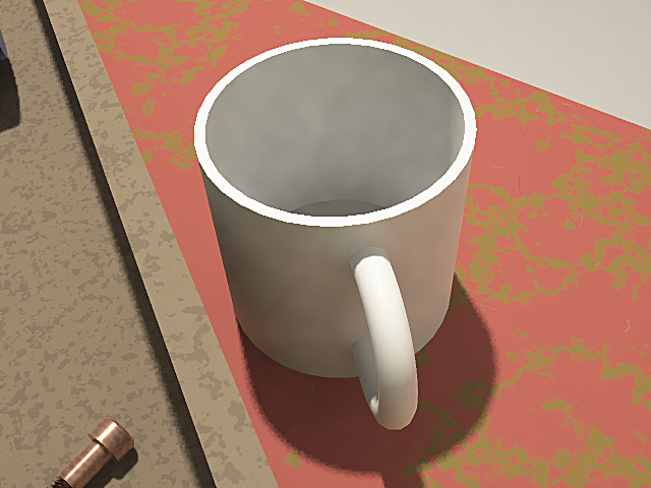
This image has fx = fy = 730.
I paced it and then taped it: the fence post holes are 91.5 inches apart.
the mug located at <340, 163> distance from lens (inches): 10.5
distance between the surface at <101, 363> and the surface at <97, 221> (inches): 2.6
